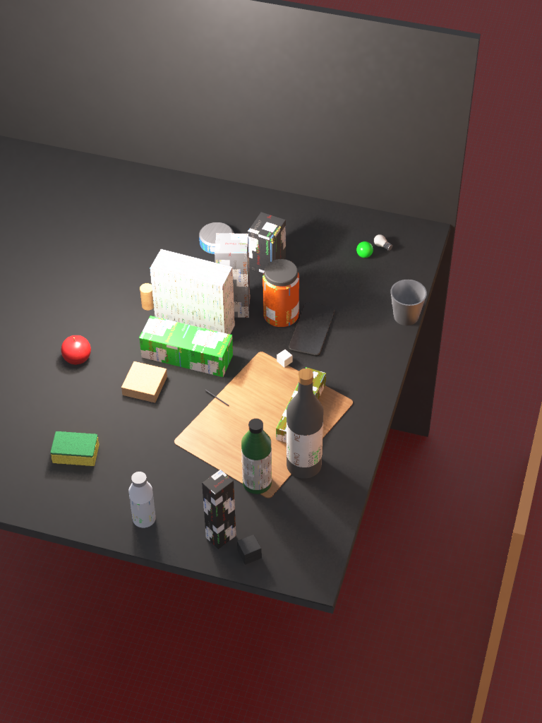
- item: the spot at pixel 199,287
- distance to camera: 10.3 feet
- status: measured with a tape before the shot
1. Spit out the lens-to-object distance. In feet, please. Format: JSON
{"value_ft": 10.3}
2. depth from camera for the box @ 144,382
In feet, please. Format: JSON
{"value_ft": 10.3}
